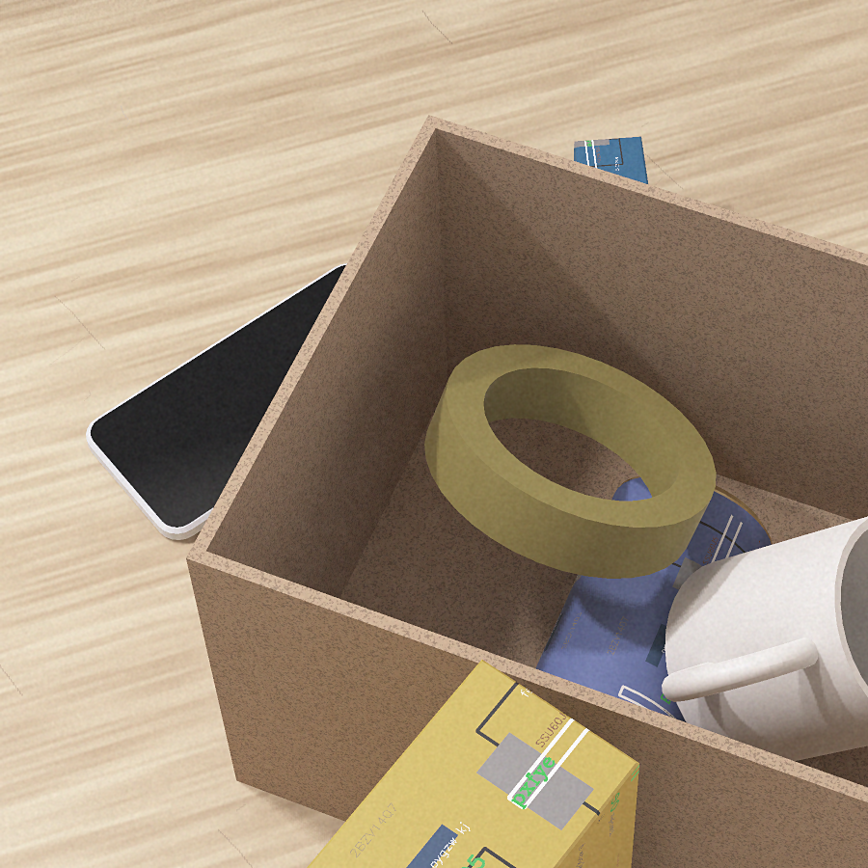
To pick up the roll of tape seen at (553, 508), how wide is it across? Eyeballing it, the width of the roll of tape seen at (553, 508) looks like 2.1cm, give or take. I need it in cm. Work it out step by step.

Depth ≈ 92.2 cm
Edge pixels: (441, 398), (696, 525)
Apparent size = √((696 − 441)² + (525 − 398)²) = 285 px
Focal length ≈ 2590 px
Physical size = depth × apparent size ÷ focal length = 92.2 × 285 ÷ 2590 = 10.1 cm
